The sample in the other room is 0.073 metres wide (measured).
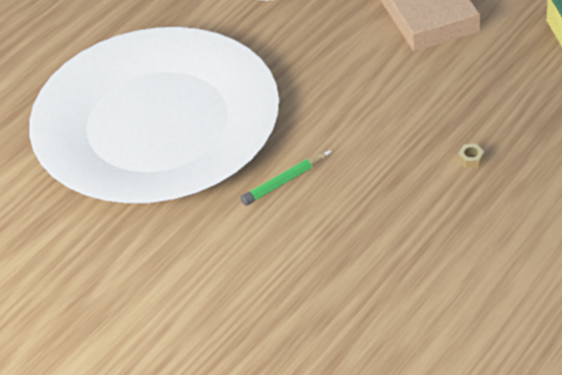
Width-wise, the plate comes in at 0.217 metres.
